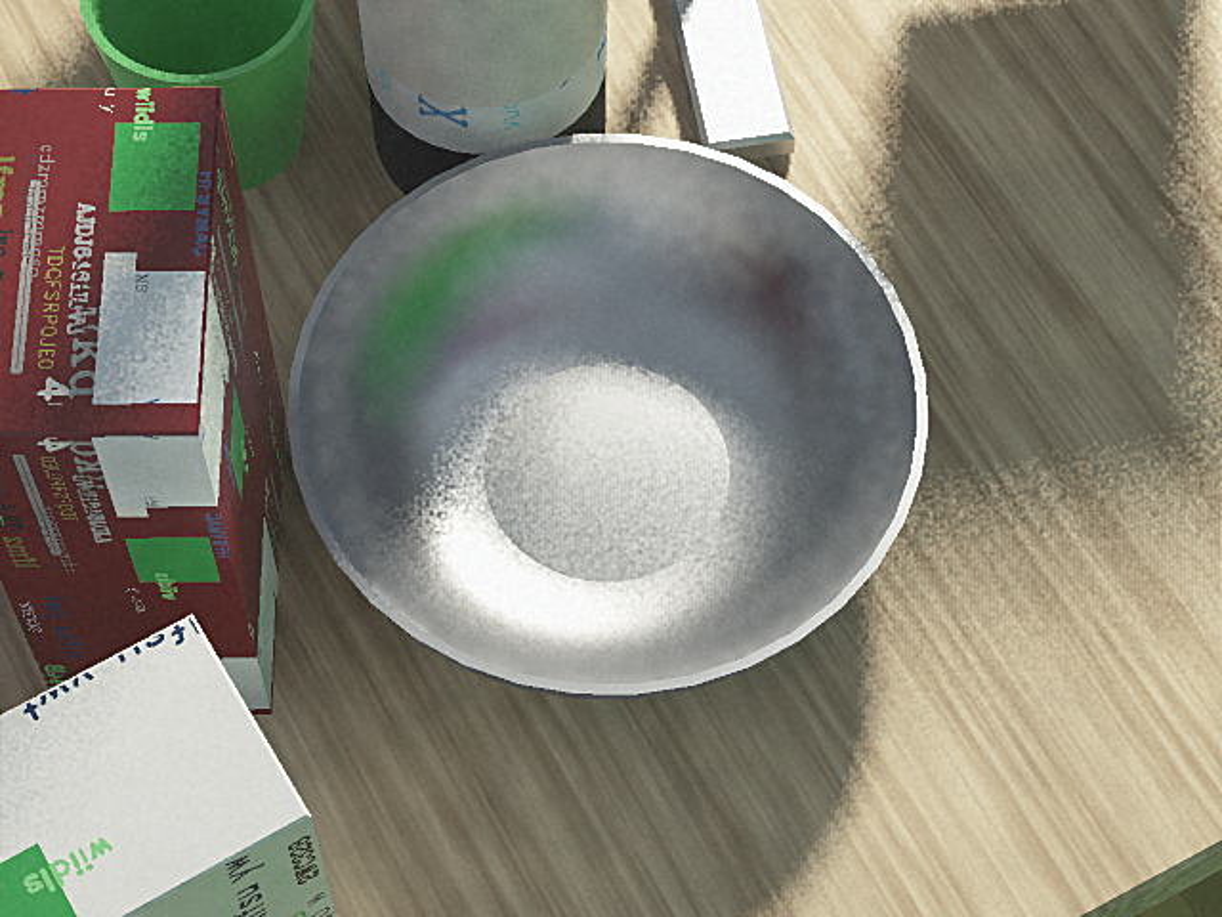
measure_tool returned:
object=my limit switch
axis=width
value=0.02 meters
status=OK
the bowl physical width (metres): 0.18
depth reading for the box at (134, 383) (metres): 0.65
